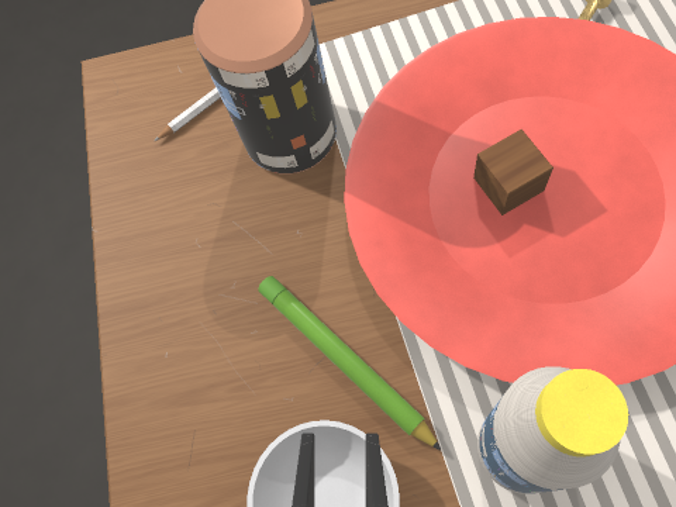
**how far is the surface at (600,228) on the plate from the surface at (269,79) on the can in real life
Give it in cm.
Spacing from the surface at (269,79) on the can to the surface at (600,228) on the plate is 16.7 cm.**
It comes to 16.7 cm.

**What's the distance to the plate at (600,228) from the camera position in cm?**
The camera is 30.9 cm from the plate at (600,228).

